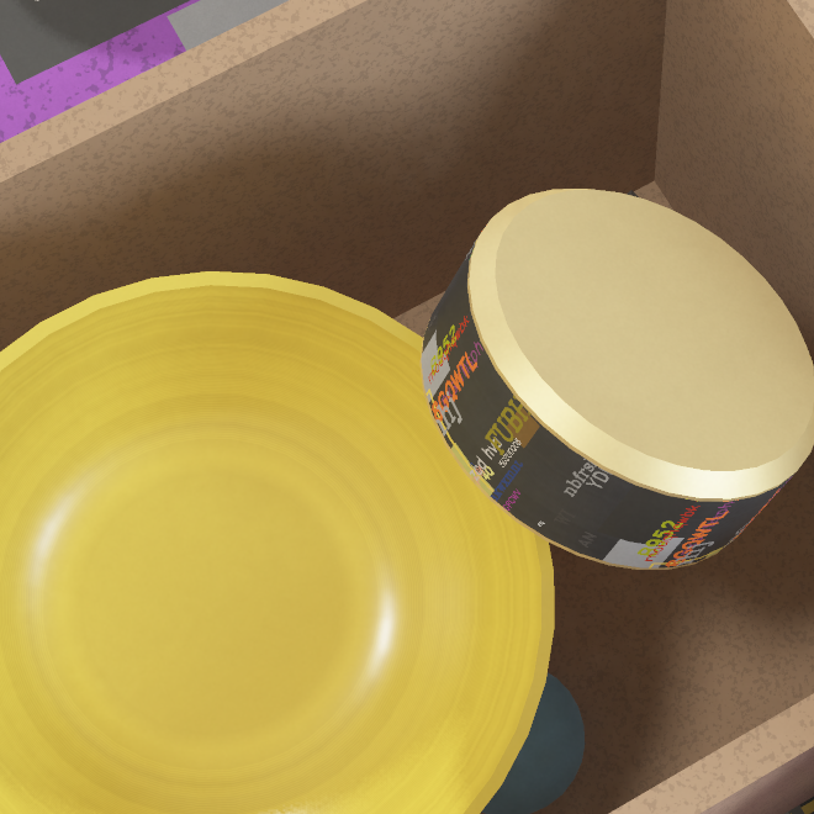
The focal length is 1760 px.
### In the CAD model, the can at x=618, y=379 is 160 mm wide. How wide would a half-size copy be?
80 mm

